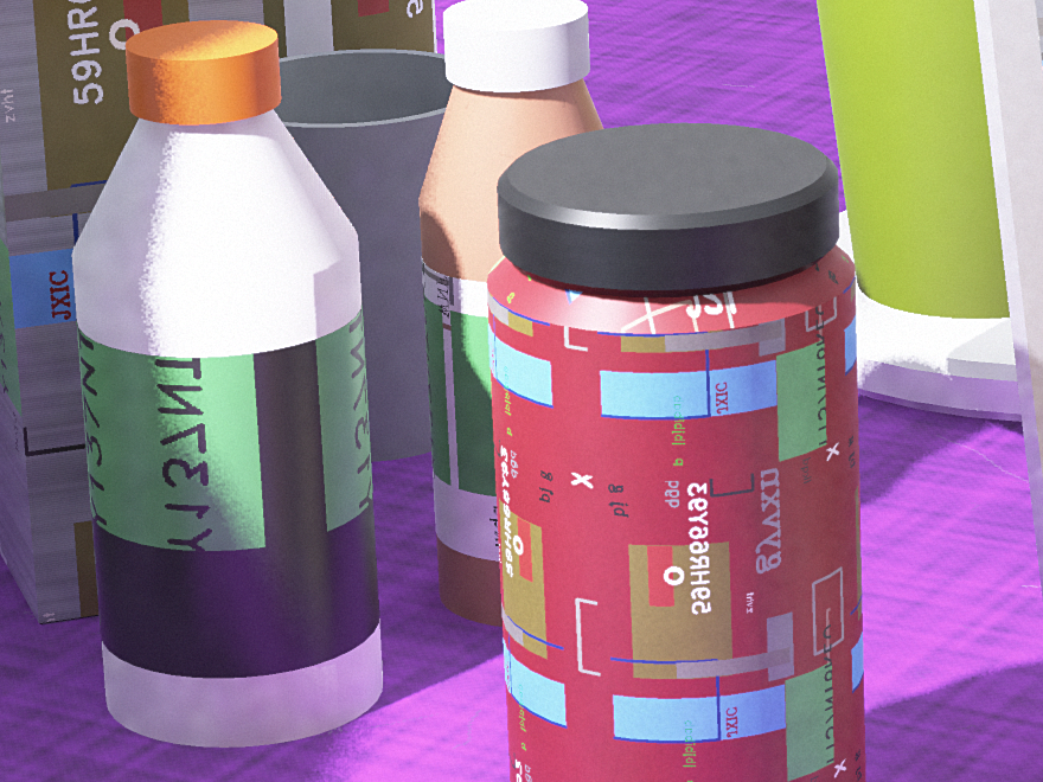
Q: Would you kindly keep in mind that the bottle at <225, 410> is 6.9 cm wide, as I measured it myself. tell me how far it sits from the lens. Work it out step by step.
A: Real size = 6.9 cm (your figure)
Opposite edges: (82, 392), (366, 374)
Size in pixels = √((366 - 82)² + (392 - 374)²) = 285 px
Focal length ≈ 4650 px
Depth = focal length × real size / size in pixels = 4650 × 6.9 / 285 = 112.6 cm
